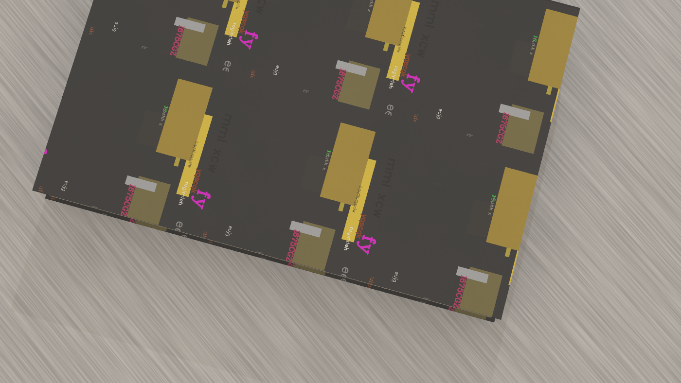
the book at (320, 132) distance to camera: 47.8 centimeters
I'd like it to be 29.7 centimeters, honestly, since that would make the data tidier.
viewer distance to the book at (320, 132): 47.8 centimeters
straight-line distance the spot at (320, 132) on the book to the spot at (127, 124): 7.8 centimeters
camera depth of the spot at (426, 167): 47.6 centimeters
